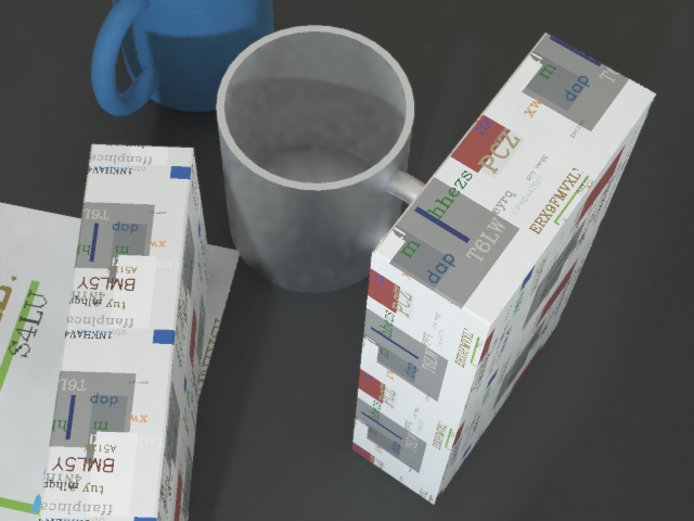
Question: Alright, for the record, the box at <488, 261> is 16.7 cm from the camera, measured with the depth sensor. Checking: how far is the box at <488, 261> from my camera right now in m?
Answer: 0.167

